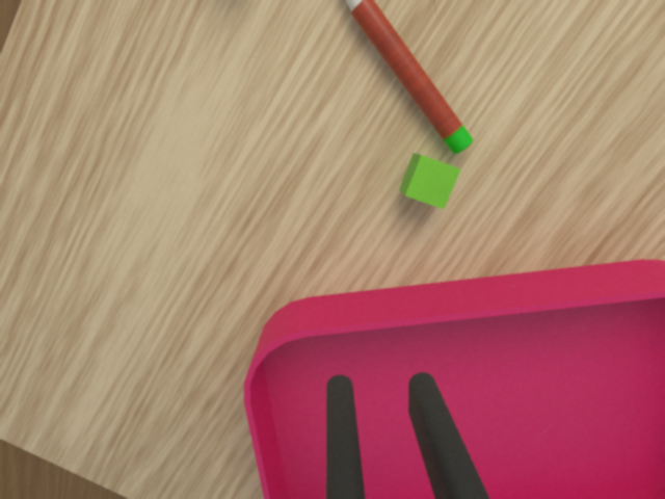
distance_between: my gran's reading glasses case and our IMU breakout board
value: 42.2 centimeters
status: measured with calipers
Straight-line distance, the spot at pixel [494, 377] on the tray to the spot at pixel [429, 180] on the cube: 13.7 centimeters.
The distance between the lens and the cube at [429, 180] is 20.7 centimeters.
